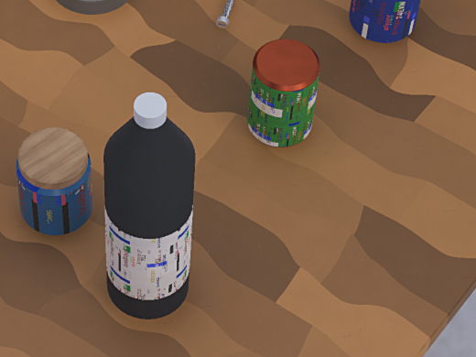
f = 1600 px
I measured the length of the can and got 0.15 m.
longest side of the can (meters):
0.15
